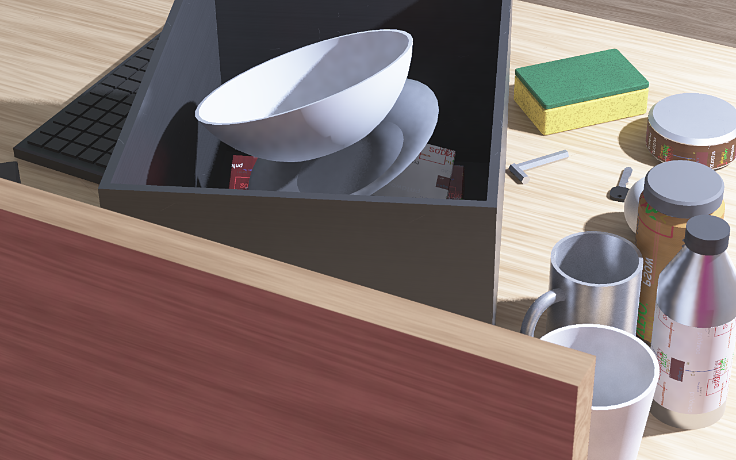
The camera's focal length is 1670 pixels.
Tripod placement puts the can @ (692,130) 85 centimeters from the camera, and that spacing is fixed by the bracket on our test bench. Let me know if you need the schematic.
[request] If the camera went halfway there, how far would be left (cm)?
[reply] 42.5
